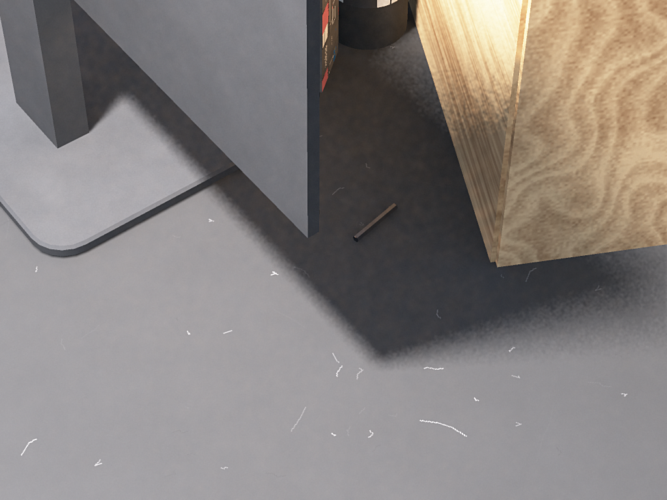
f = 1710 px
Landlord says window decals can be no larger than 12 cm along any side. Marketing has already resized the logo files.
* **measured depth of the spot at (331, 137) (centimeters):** 118
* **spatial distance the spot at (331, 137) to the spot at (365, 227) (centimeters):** 9
